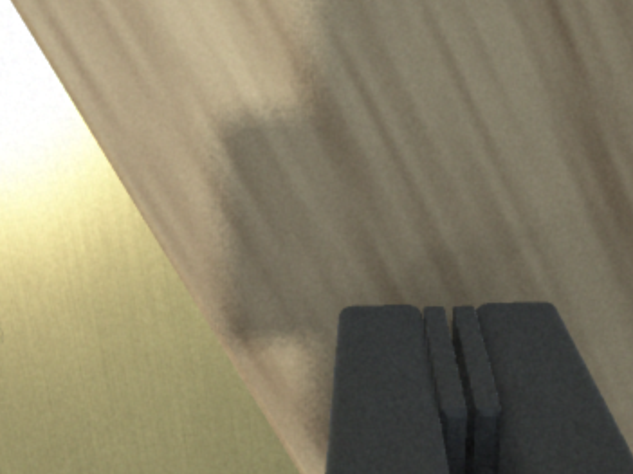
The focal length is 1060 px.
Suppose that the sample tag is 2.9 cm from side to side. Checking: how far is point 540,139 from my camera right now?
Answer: 9 cm
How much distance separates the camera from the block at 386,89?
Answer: 8.8 cm
